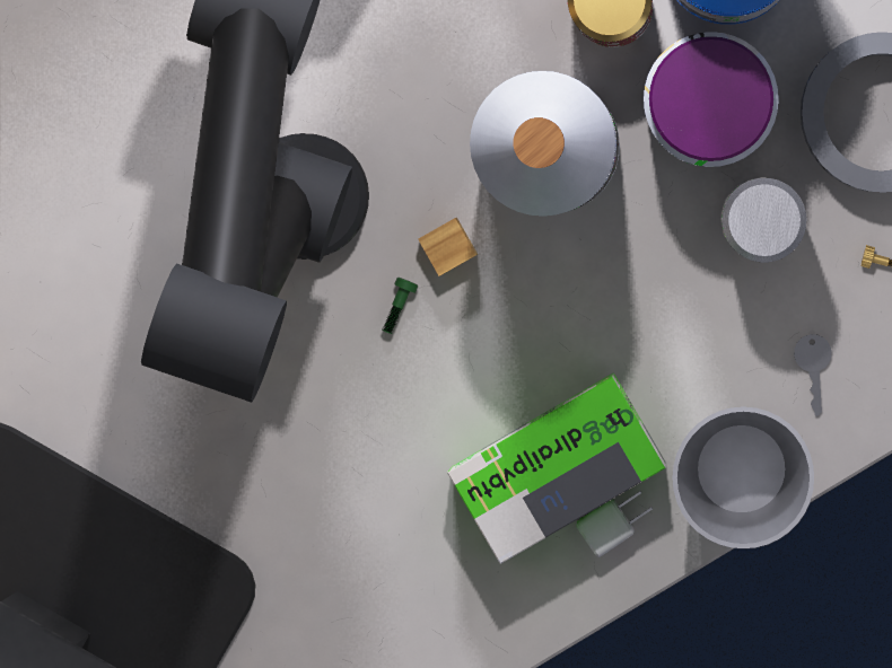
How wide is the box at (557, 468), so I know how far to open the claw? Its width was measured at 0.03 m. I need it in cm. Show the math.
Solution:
Actual span ≈ 3.0 cm, as given
So the width is 3.0 cm.
